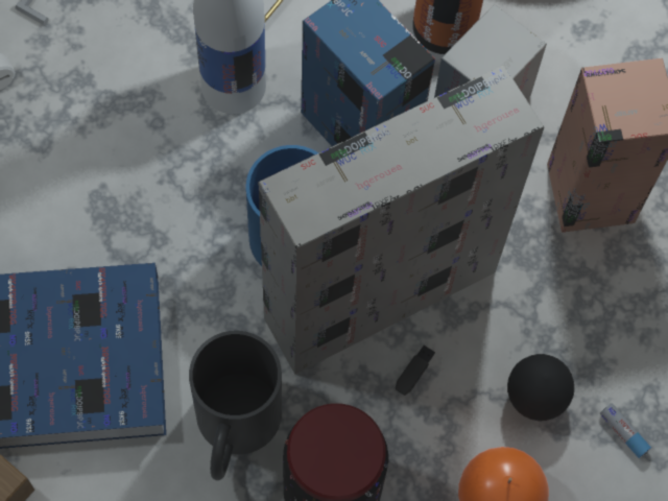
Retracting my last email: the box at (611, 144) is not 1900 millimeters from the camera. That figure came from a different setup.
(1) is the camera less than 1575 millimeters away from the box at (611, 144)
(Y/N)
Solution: Y
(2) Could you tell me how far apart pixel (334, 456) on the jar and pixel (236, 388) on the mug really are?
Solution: approx. 177 millimeters
